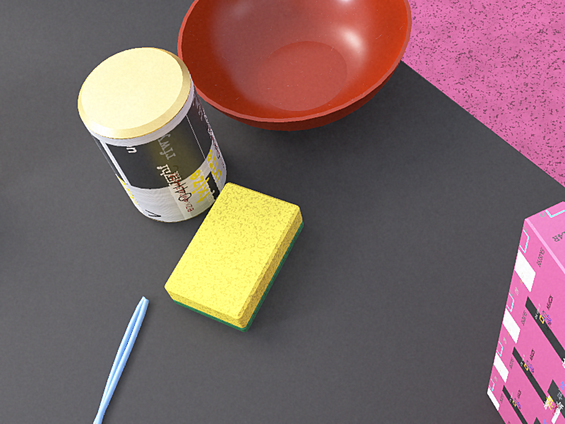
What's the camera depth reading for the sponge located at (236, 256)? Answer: 50.1cm
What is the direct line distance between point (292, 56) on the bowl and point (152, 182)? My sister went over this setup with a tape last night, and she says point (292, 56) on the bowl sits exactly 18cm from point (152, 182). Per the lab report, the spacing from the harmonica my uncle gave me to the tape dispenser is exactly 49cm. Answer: 18cm
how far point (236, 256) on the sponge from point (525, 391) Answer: 20.7cm
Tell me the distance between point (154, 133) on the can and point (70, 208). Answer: 14.7cm
